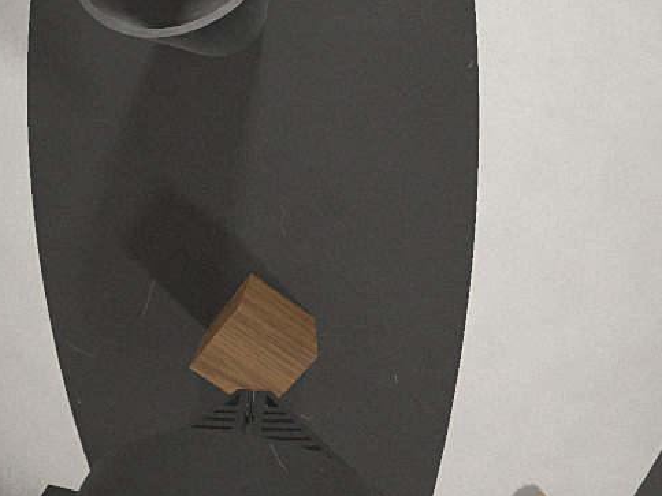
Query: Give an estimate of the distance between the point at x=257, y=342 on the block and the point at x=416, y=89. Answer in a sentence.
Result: I get 16.1 centimetres.
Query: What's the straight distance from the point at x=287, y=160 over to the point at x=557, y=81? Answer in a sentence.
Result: I get 17.7 centimetres.
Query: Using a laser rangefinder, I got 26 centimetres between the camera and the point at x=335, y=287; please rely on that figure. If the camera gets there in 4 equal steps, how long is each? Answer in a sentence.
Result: That would be 6.5 centimetres.
